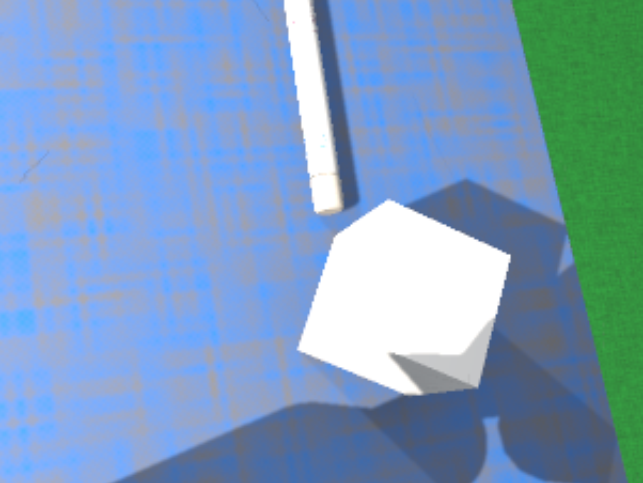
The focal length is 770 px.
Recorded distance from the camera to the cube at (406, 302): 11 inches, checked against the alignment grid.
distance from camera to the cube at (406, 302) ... 11 inches
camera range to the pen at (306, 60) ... 13.3 inches
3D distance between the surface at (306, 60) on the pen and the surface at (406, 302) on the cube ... 4.8 inches
